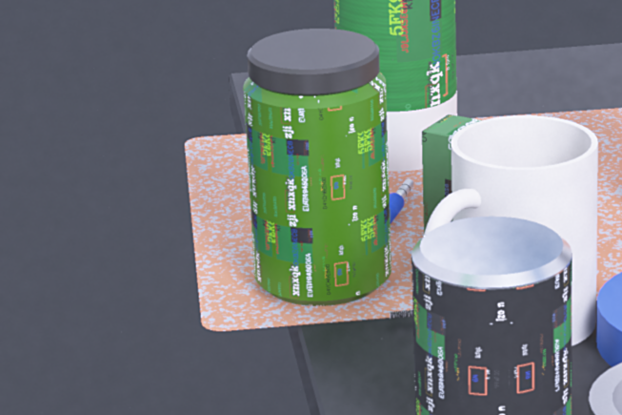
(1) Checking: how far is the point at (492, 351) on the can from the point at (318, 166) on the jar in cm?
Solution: 21.5 centimetres.
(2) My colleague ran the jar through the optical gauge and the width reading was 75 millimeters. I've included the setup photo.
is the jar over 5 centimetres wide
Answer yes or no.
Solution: Yes.
